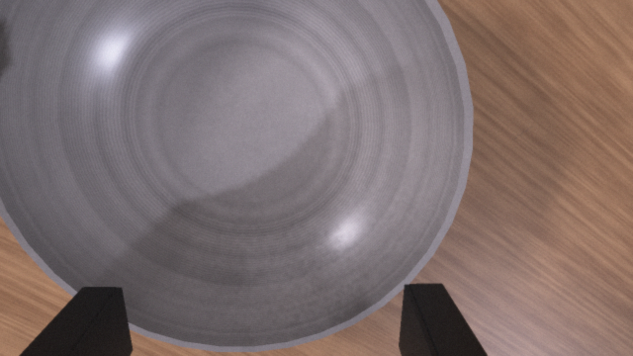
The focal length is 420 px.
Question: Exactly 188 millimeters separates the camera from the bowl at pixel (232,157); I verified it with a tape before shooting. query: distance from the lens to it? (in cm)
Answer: 18.8 cm

